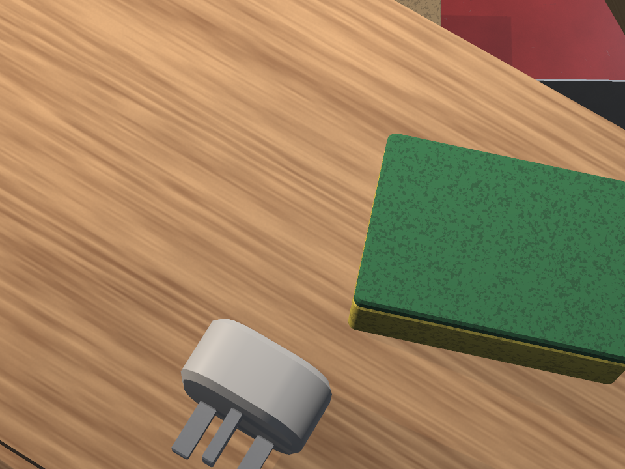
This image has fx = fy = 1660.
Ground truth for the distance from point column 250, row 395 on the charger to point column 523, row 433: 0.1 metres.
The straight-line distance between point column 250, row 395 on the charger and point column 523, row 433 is 0.1 metres.
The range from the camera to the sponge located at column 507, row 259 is 0.529 metres.
